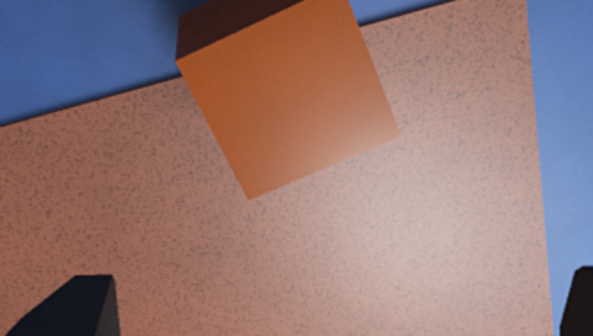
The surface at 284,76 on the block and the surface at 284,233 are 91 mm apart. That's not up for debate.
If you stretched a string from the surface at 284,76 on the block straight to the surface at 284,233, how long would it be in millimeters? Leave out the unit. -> 91
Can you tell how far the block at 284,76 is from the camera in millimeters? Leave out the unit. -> 185
